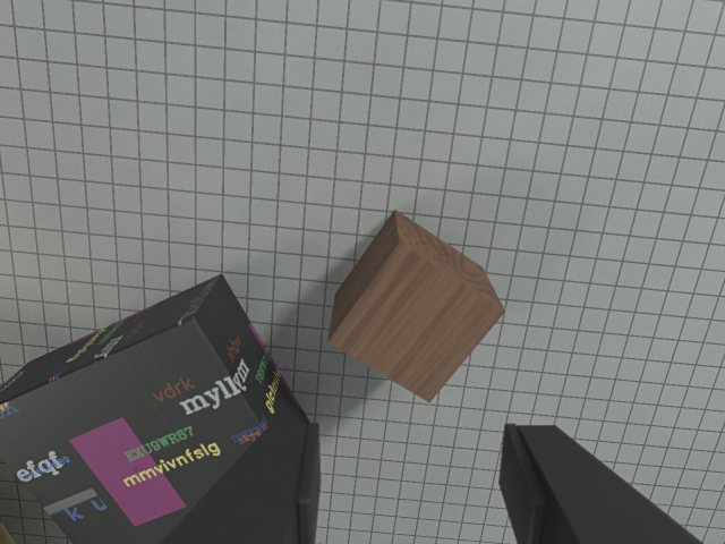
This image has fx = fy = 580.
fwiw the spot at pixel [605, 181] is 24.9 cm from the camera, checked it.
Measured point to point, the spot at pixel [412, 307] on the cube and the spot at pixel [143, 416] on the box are 11.9 cm apart.
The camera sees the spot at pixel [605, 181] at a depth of 24.9 cm.
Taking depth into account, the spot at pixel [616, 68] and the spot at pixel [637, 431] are 17.6 cm apart.
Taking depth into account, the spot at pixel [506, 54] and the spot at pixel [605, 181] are 6.9 cm apart.
